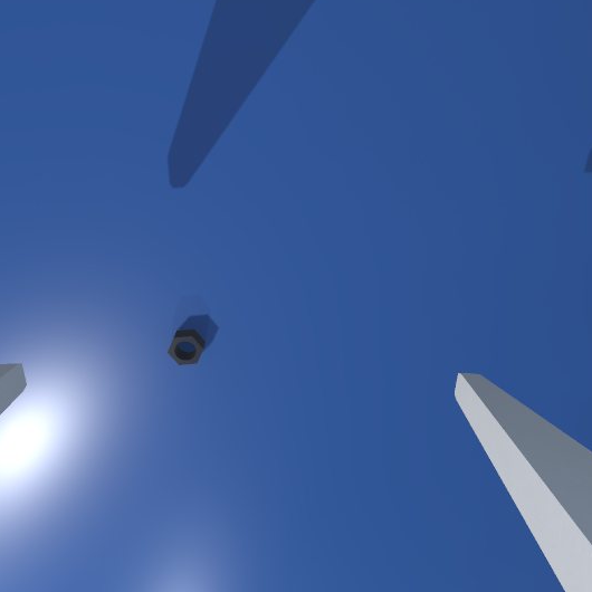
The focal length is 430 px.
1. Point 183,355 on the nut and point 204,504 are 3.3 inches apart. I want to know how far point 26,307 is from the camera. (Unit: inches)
approx. 6.4 inches
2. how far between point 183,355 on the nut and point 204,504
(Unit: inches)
3.3 inches
